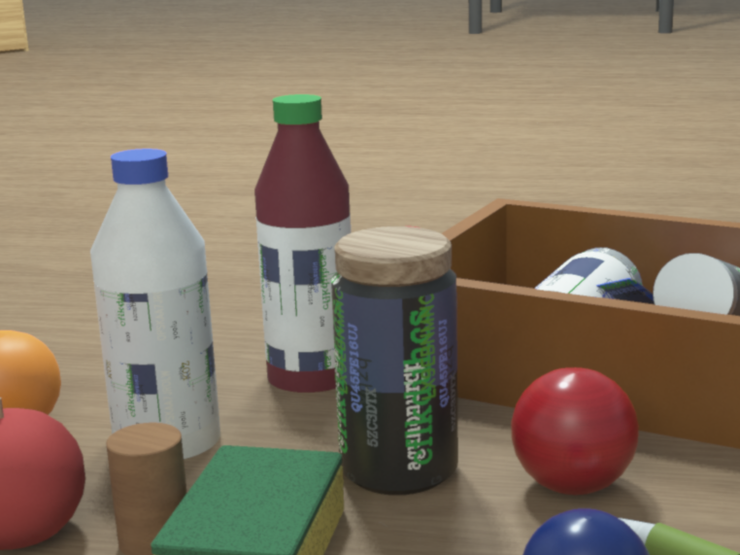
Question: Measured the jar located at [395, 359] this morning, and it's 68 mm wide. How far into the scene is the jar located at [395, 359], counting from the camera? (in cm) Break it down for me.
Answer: True span = 6.8 cm (given)
Edge pixels: (335, 362), (456, 359)
Apparent span = √((456 − 335)² + (362 − 359)²) = 121 px
Focal length ≈ 1190 px
Depth = focal length × true span ÷ apparent span = 1190 × 6.8 ÷ 121 = 66.9 cm
